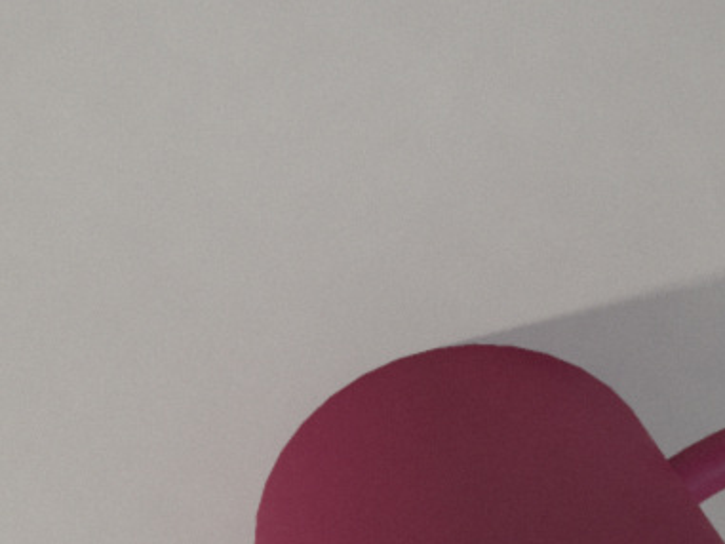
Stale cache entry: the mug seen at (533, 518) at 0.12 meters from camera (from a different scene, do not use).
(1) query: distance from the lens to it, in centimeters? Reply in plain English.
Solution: 15.7 centimetres, roughly.
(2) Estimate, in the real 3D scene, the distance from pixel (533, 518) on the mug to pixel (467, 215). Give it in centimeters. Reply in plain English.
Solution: ~6.5 centimetres
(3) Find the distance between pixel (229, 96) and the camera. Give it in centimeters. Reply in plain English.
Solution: Close to 19.4 centimetres.
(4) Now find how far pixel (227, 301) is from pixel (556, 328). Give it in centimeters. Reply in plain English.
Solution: 6.1 centimetres
